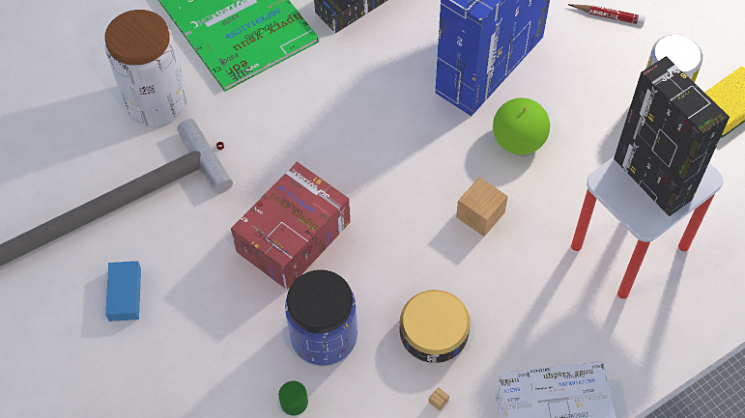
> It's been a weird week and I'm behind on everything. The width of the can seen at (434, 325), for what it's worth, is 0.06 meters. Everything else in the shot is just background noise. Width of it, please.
0.06 meters
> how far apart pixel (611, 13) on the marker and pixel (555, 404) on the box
0.45 meters
